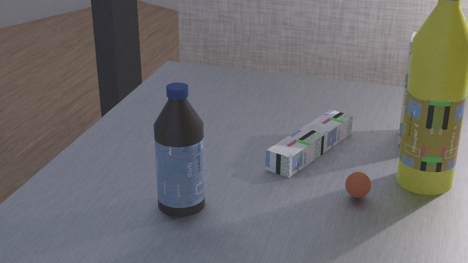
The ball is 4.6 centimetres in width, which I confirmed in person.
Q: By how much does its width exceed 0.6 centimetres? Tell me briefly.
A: Going by the figure you gave, it's 4 centimetres.
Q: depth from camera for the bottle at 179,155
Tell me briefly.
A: Depth: 117.9 centimetres.
